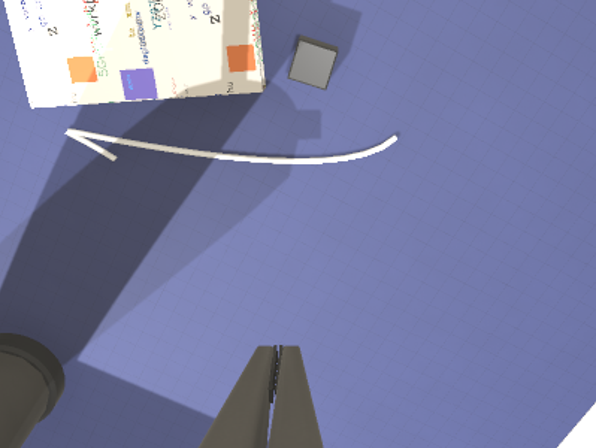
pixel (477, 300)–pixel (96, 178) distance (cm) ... 33.3
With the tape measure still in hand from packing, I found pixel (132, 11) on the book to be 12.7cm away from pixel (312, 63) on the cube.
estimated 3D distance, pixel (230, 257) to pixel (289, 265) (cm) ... 4.8
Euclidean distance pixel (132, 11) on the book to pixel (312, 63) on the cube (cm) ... 12.7
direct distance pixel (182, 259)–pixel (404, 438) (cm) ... 26.6
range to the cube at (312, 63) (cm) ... 38.1
